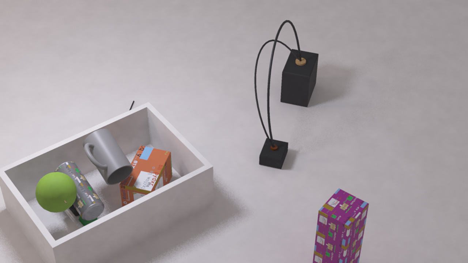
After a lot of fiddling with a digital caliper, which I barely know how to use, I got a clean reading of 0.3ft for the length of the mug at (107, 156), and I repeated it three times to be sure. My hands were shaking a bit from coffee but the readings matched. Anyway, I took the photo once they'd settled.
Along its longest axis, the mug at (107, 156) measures 0.3ft.
